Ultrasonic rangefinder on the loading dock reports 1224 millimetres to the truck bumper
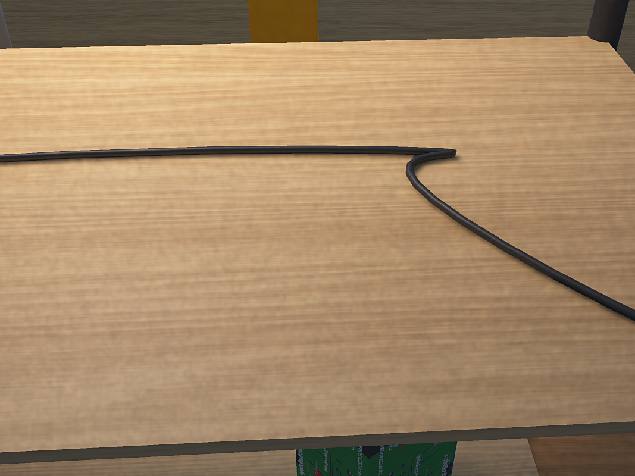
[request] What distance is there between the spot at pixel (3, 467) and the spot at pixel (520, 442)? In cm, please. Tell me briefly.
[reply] The straight-line distance between the spot at pixel (3, 467) and the spot at pixel (520, 442) is 37.2cm.
